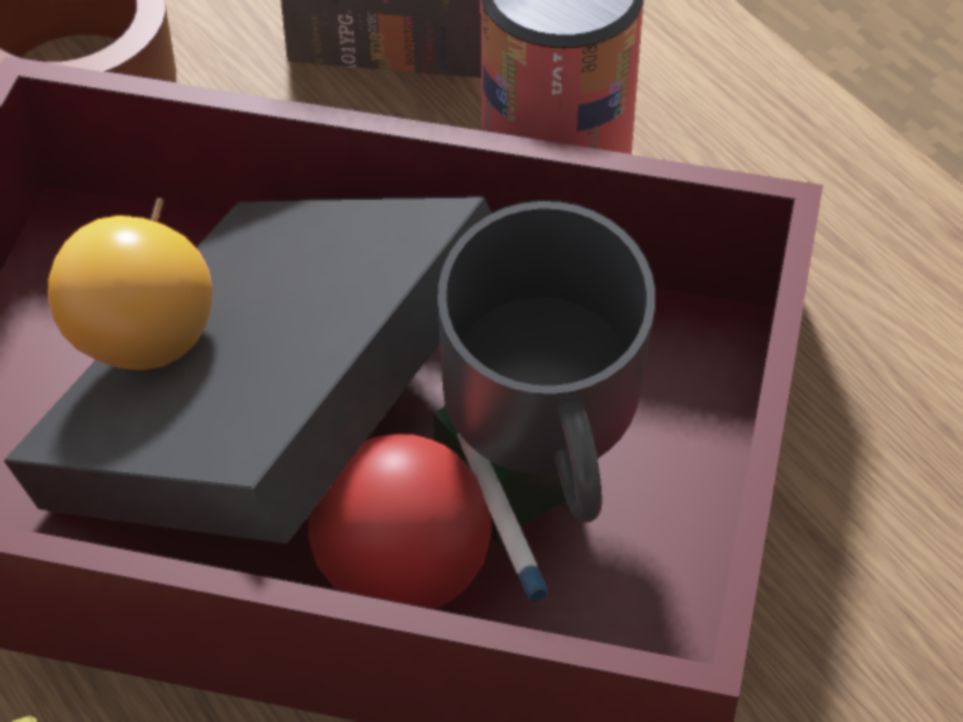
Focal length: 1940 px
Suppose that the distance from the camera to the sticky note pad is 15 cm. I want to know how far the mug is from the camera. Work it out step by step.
Real size ~ 8.0 cm
Opposite edges: (440, 340), (643, 374)
Size in pixels = sqrt((643 - 440)**2 + (374 - 340)**2) = 206 px
Distance from the camera = focal length * real size / size in pixels = 1940 * 8.0 / 206 = 75.3 cm
